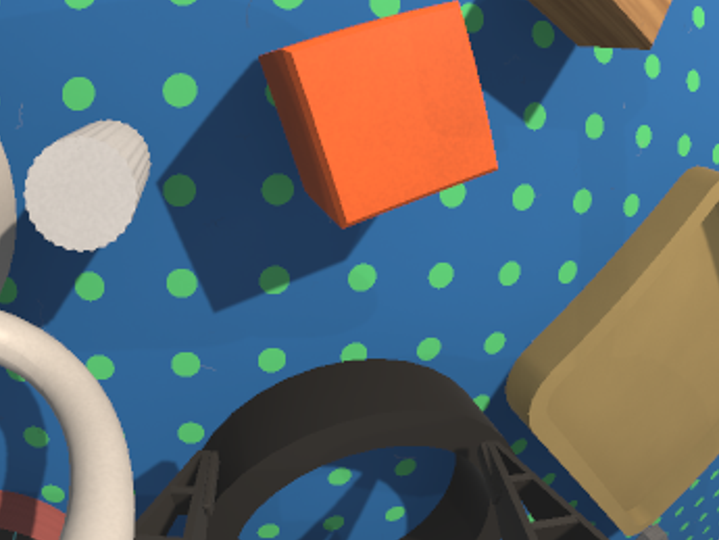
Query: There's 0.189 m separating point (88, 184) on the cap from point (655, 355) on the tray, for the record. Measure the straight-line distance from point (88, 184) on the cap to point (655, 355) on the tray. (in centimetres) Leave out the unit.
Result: 18.9
